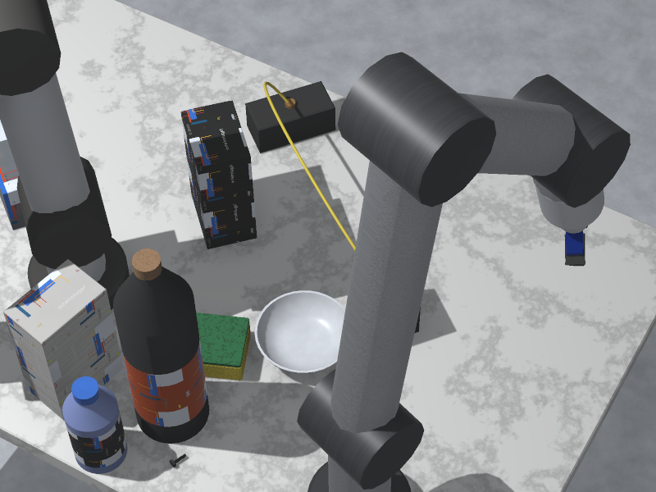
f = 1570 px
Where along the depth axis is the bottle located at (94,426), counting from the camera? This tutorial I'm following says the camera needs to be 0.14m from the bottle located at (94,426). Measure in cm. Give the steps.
Physical size: about 6.1 cm
Edges: (68, 431), (121, 418)
Size in the image = sqrt((121 - 68)^2 + (431 - 418)^2) = 55 px
Depth = focal length * physical size / size in the image = 1570 * 6.1 / 55 = 174.1 cm
